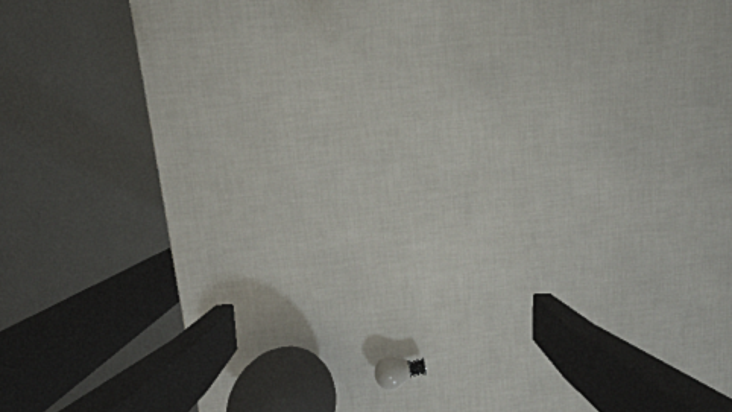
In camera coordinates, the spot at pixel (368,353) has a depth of 25.5 centimeters.
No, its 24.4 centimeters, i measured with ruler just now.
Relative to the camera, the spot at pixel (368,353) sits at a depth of 24.4 centimeters.
